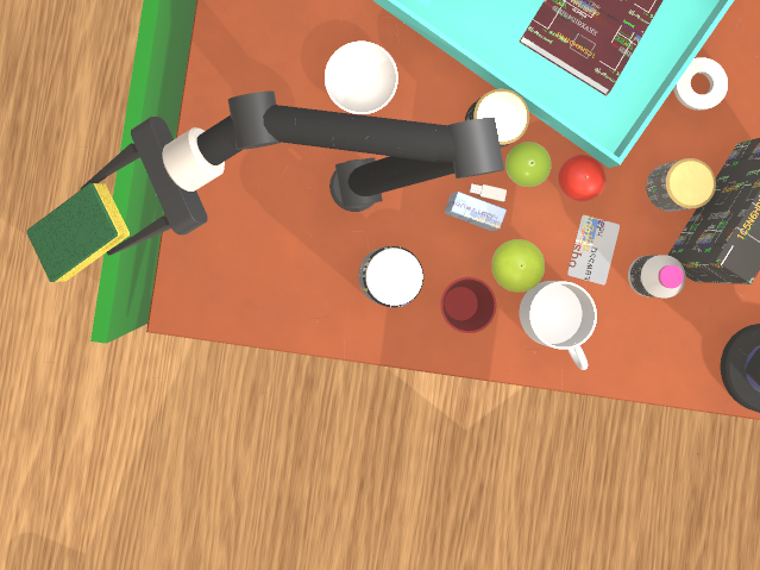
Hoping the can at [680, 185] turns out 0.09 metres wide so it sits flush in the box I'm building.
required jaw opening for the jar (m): 0.08
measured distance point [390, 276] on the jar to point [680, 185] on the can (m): 0.4
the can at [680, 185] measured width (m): 0.06
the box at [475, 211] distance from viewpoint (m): 2.19
